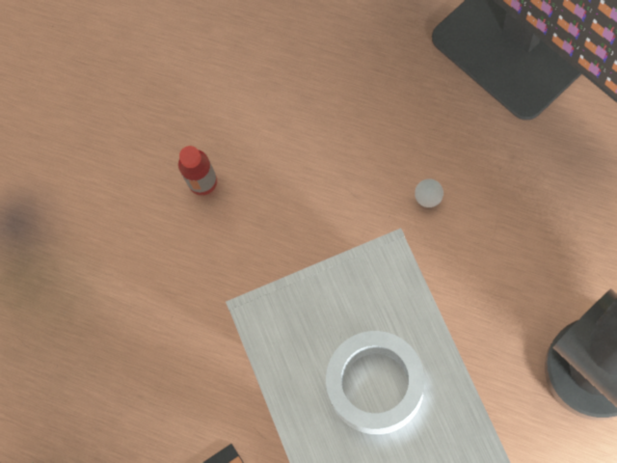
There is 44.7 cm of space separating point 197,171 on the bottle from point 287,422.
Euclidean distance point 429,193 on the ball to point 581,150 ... 24.1 cm
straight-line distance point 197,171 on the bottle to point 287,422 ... 44.7 cm
